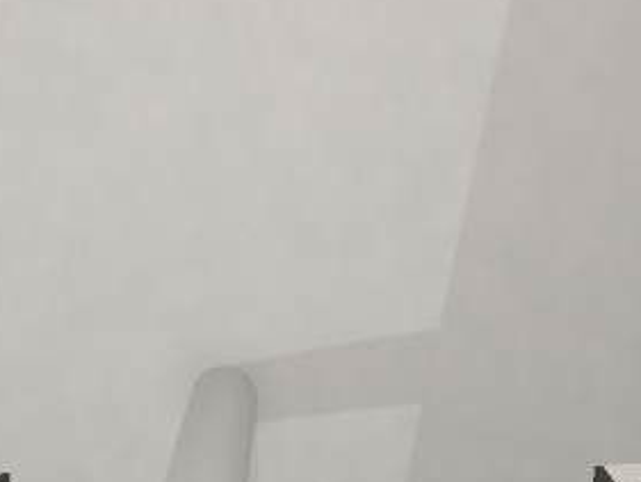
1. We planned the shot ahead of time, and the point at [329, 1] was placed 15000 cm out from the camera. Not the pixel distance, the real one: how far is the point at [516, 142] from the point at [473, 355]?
~29 cm.
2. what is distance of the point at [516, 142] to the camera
~86.5 cm.
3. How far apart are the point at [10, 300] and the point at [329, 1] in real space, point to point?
~55.6 cm.
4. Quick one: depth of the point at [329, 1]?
15000 cm can't be right. It looks like about 80.9 cm.
